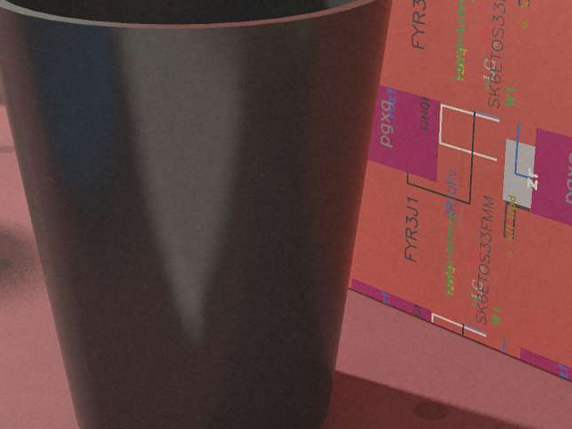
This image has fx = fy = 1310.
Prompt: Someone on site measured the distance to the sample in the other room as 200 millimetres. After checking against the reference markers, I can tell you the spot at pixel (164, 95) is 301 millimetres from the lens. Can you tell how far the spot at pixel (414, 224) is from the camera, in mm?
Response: 431

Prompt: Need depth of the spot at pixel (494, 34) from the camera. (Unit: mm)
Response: 386

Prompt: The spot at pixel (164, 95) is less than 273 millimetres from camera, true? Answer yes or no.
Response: No

